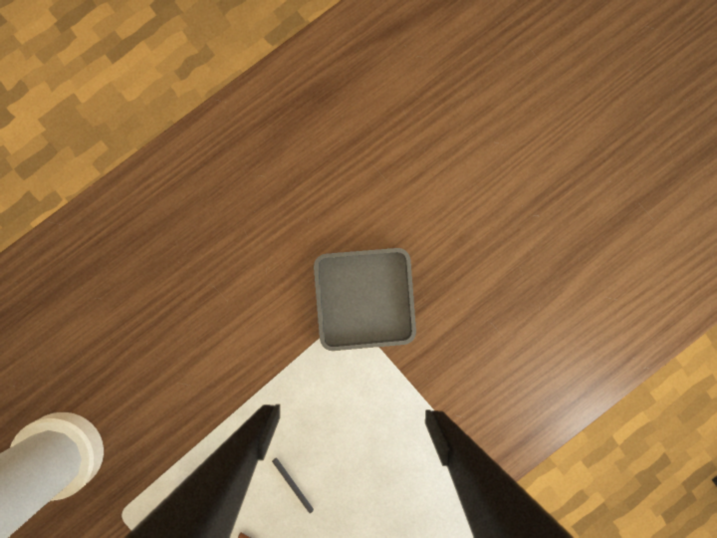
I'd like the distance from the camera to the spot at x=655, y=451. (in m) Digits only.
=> 1.316
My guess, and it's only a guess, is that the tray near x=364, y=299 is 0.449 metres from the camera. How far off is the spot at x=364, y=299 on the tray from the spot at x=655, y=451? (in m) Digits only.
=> 1.391
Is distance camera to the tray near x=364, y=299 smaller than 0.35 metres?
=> No.
